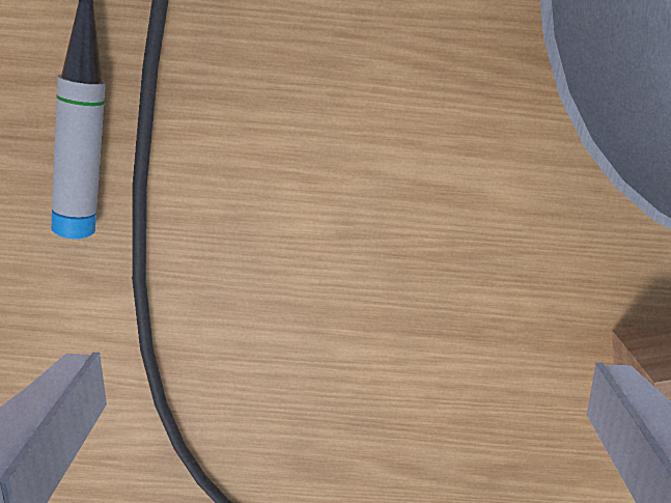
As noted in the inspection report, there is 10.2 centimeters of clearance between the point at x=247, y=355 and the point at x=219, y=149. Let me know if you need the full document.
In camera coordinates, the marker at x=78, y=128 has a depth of 26.1 centimeters.
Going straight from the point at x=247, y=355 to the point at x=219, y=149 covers 10.2 centimeters.
